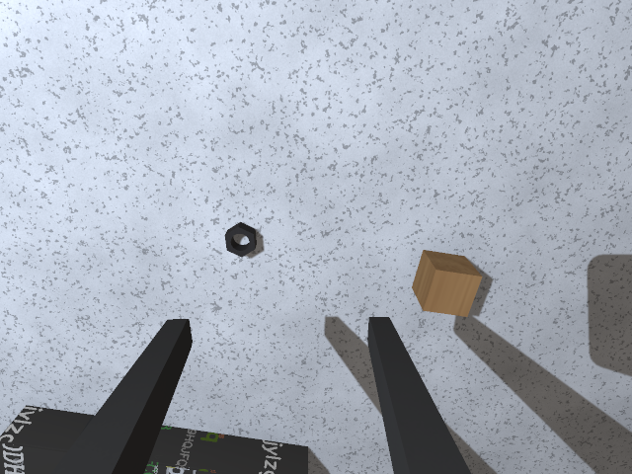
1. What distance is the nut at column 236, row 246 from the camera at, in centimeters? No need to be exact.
Approximately 23 centimetres.
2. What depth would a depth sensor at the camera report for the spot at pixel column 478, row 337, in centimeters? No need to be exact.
Approximately 26 centimetres.
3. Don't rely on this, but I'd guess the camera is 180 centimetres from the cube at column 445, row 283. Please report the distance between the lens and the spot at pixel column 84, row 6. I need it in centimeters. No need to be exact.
Approximately 19 centimetres.
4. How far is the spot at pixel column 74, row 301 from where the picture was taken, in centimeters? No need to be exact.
Approximately 25 centimetres.
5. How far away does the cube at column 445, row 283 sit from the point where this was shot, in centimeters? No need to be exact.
Approximately 22 centimetres.
